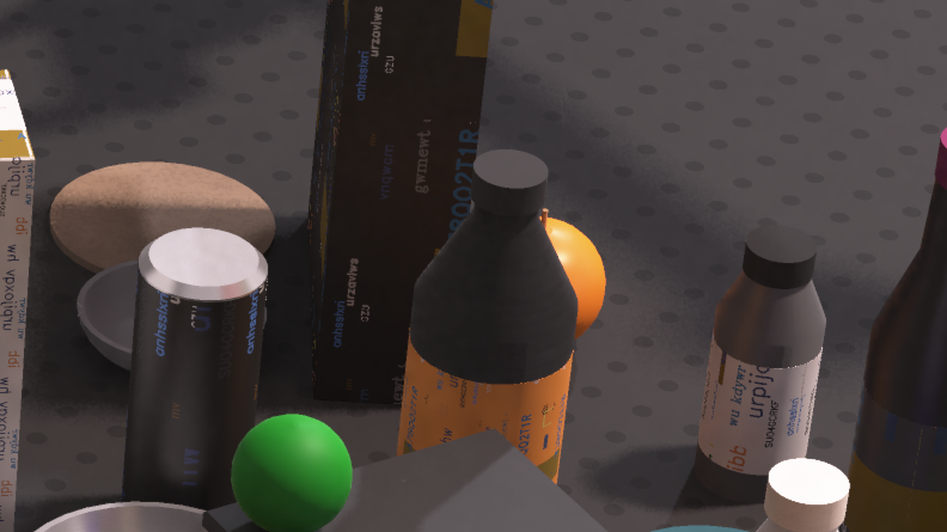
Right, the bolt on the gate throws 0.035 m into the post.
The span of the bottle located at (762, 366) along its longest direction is 0.12 m.
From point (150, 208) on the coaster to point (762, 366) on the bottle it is 0.34 m.
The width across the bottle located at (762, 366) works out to 0.05 m.
